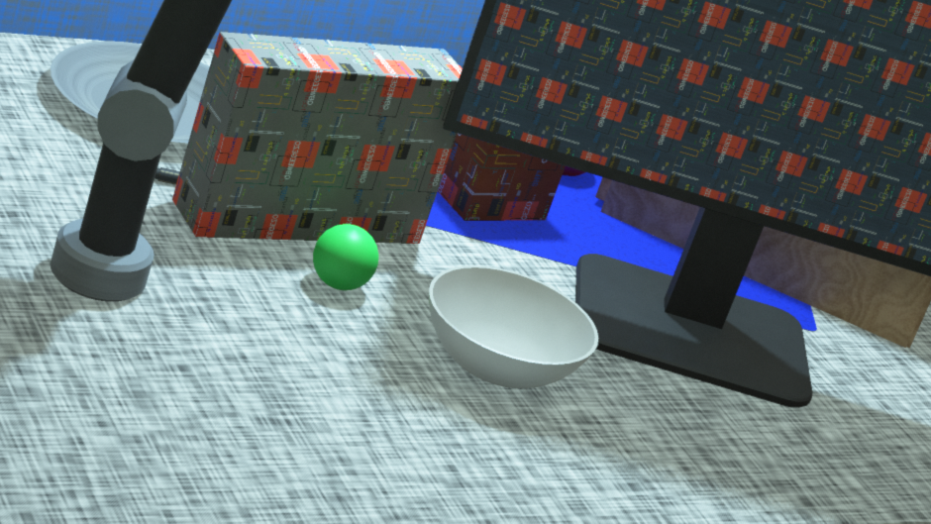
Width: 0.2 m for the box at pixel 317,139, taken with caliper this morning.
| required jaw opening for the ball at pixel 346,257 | 0.05 m |
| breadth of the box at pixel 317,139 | 0.2 m |
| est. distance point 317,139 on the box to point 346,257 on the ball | 0.09 m |
